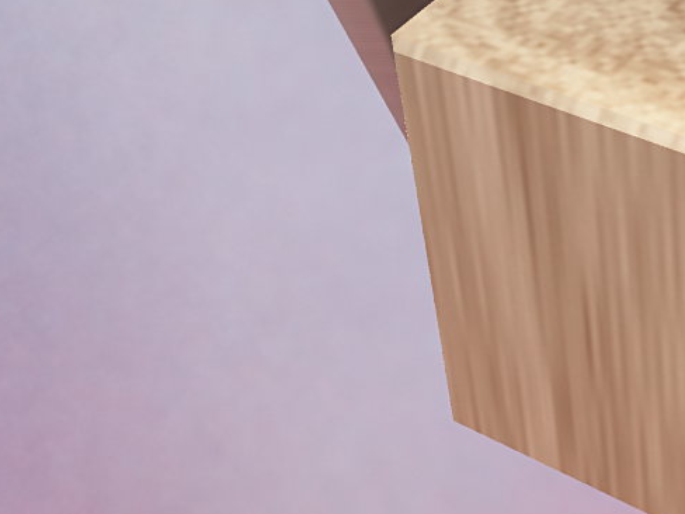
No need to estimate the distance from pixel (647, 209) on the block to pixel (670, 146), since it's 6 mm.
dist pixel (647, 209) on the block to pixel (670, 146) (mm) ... 6
